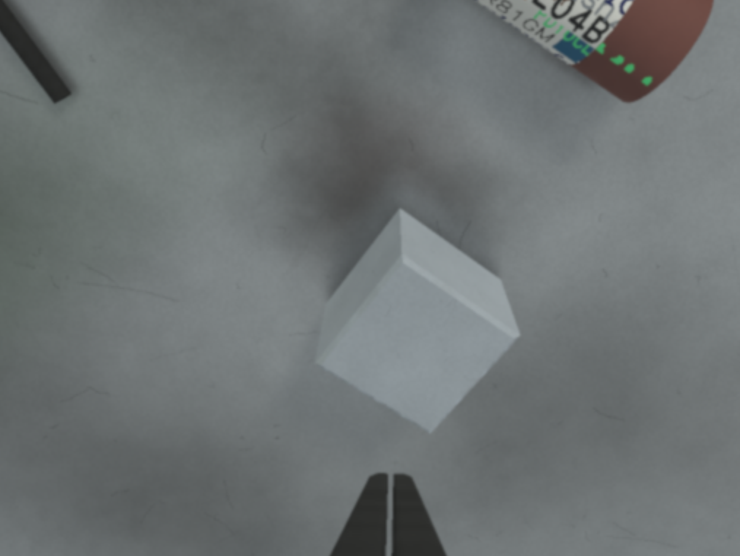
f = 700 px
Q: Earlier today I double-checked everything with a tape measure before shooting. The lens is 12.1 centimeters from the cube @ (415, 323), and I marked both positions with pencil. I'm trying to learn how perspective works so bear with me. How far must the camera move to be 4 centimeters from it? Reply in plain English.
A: That would be 8.1 centimeters.
